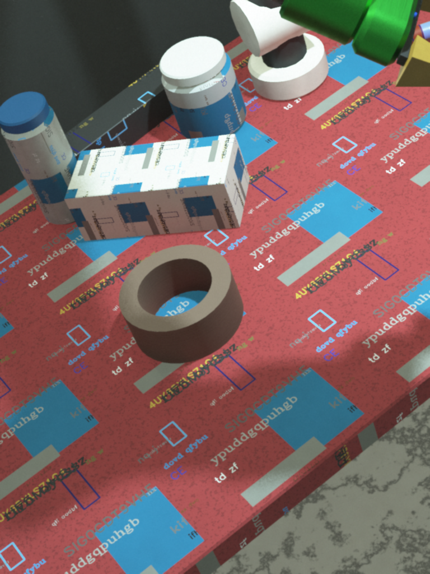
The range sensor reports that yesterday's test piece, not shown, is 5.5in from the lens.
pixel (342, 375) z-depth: 43in
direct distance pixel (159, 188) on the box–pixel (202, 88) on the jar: 5.8in
